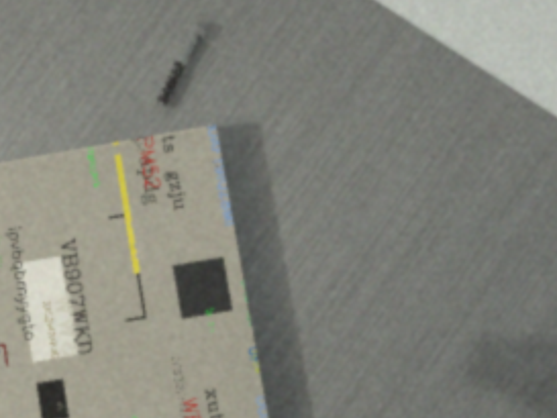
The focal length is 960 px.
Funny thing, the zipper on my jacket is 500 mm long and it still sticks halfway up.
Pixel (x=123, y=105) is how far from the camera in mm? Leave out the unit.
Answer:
240
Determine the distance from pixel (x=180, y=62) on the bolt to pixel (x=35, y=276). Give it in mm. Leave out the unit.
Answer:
64
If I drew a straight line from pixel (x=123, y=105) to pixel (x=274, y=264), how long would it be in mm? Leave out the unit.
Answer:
54
